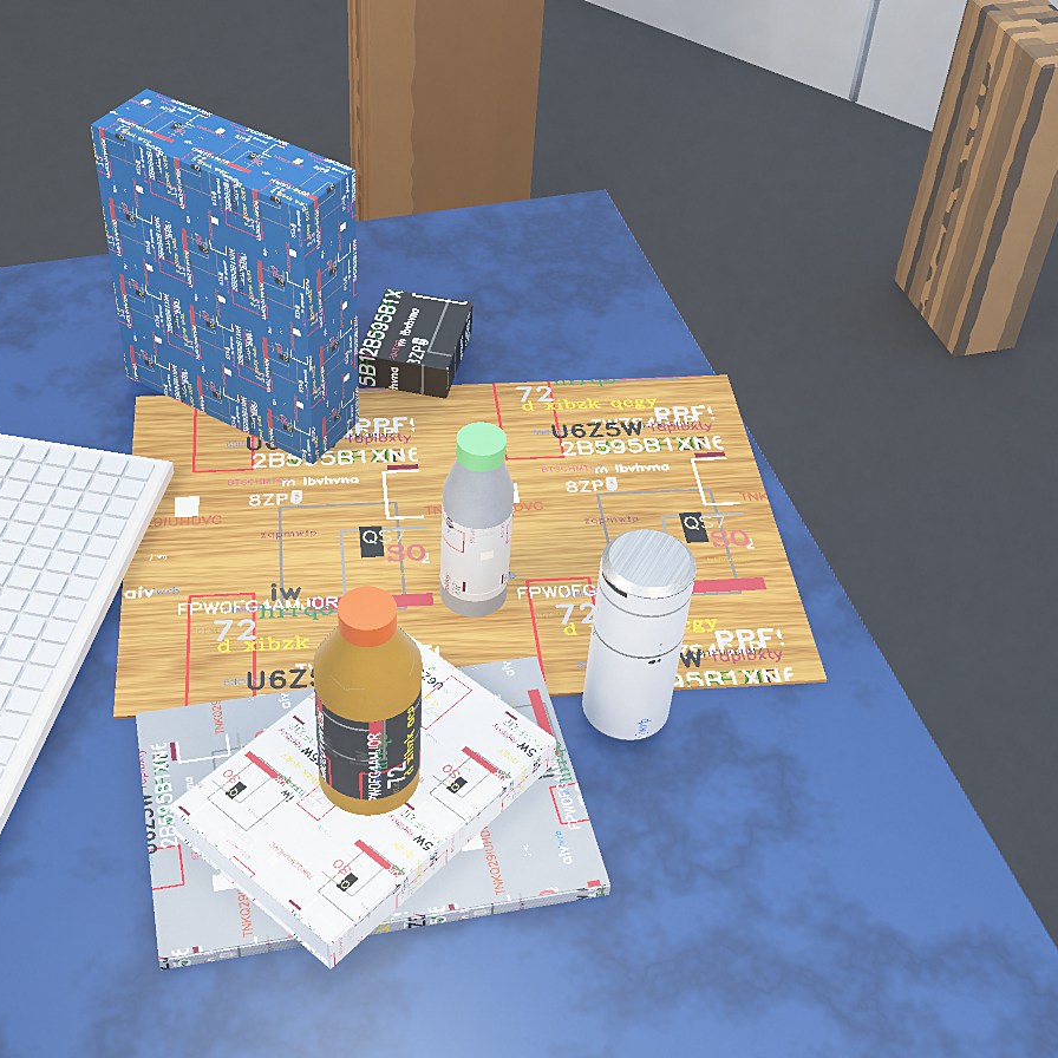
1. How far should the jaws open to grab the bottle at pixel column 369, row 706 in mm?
55
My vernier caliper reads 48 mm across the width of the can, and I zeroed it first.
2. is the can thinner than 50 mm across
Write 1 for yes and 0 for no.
1
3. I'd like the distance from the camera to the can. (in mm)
855
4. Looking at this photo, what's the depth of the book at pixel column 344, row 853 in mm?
828
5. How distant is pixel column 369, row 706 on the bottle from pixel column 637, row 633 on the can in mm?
158
